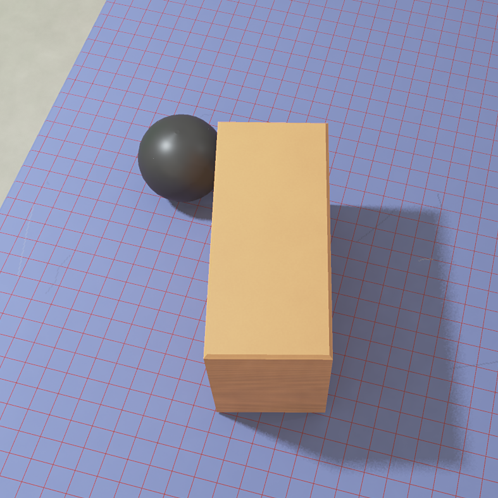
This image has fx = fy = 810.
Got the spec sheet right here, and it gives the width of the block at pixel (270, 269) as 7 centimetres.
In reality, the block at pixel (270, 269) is 7 centimetres wide.
